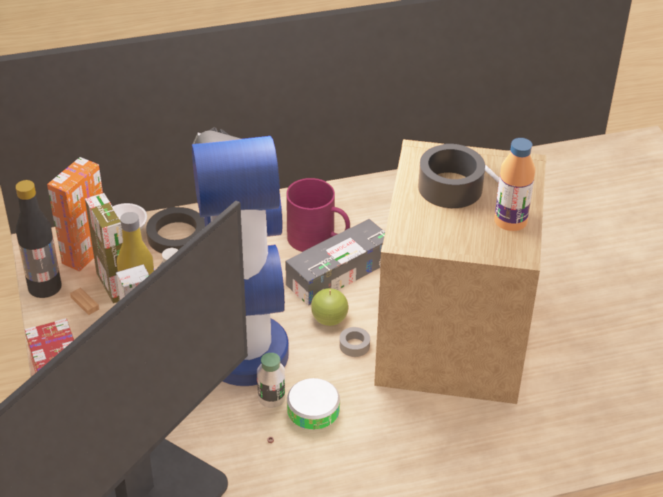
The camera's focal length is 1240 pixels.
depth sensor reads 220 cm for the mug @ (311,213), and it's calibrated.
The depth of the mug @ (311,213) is 220 cm.
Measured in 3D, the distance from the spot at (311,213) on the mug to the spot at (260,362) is 32 cm.
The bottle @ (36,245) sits 209 cm from the camera.
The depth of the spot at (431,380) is 200 cm.
